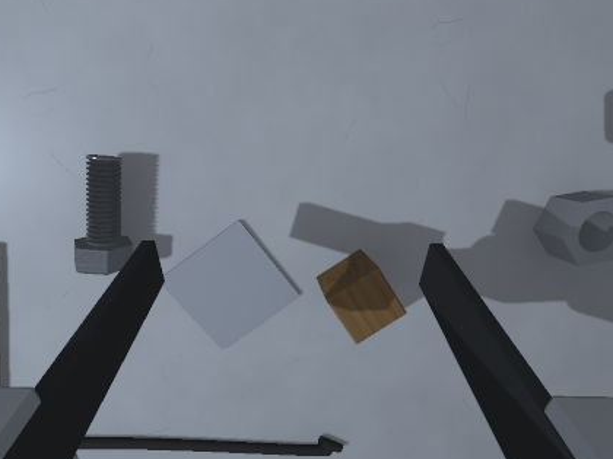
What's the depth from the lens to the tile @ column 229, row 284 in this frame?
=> 0.186 meters
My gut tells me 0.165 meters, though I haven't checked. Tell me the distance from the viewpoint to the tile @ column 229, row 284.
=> 0.186 meters
